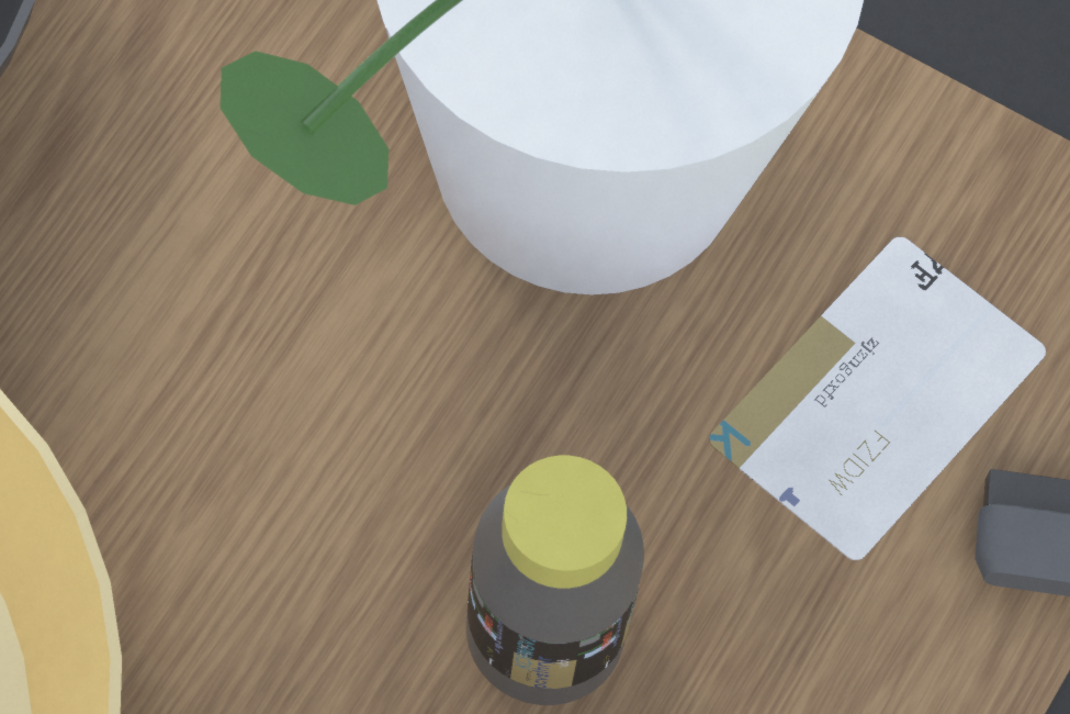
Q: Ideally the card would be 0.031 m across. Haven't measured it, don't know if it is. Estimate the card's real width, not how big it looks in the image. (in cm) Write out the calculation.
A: Distance ≈ 86.2 cm
Opposite edges: (806, 331), (950, 461)
Size in the image = √((950 − 806)² + (461 − 331)²) = 194 px
Focal length ≈ 3100 px
Actual size = distance × size in the image / focal length = 86.2 × 194 / 3100 = 5.4 cm
